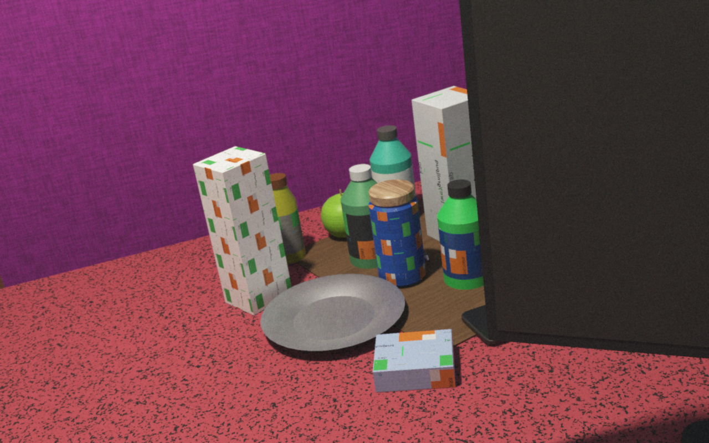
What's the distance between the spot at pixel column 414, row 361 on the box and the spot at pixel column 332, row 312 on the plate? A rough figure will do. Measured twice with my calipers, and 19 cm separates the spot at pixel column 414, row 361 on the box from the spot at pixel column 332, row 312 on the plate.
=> 19 cm
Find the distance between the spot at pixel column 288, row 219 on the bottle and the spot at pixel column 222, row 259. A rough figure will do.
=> roughly 13 cm
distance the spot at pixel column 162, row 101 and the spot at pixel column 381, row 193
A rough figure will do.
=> roughly 55 cm
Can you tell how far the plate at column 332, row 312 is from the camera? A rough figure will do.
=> roughly 108 cm
